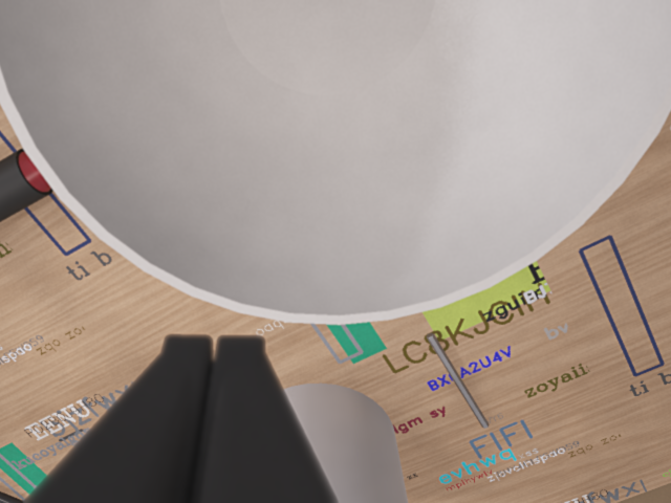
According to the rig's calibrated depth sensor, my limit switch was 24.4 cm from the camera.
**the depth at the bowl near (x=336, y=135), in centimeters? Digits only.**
21.6

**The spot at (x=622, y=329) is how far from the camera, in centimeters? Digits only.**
26.9

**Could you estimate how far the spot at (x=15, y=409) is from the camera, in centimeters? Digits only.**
27.2

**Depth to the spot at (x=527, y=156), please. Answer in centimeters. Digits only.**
19.3

